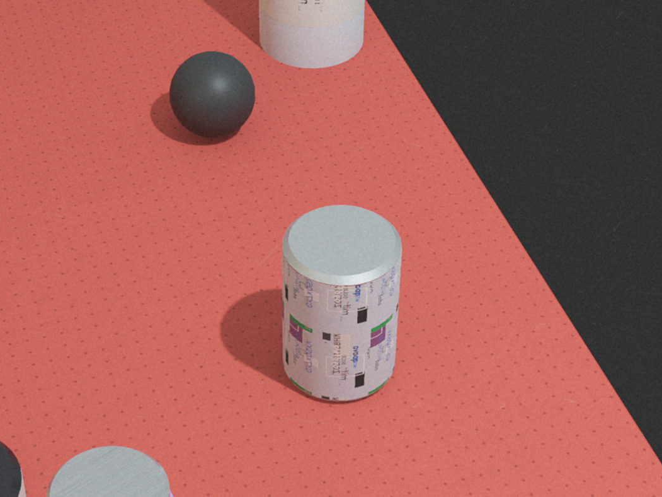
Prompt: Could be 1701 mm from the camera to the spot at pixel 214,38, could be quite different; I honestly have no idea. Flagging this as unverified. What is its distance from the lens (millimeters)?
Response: 1302 mm.

